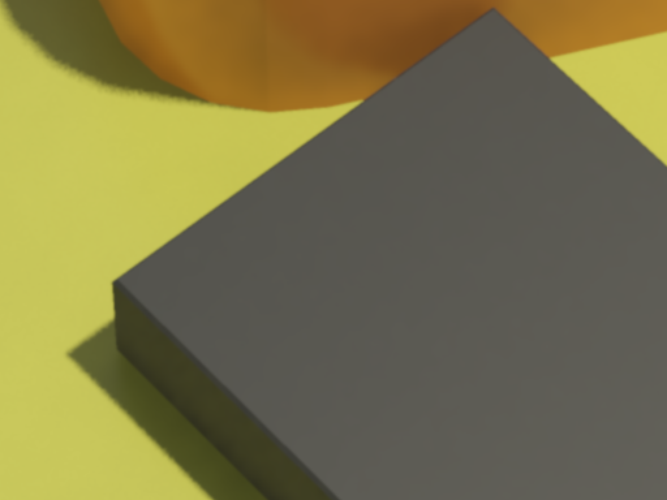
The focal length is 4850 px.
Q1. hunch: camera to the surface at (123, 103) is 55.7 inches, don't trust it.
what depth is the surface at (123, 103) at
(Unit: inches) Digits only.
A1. 34.9

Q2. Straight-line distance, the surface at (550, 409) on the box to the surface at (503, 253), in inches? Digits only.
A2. 1.3

